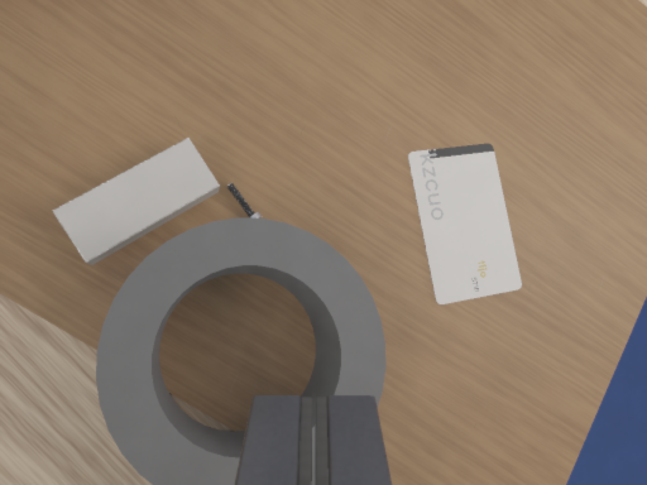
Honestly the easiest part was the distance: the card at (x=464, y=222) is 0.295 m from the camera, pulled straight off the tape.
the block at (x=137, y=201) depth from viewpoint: 0.24 m
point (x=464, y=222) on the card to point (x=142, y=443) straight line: 0.197 m
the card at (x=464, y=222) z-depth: 0.295 m
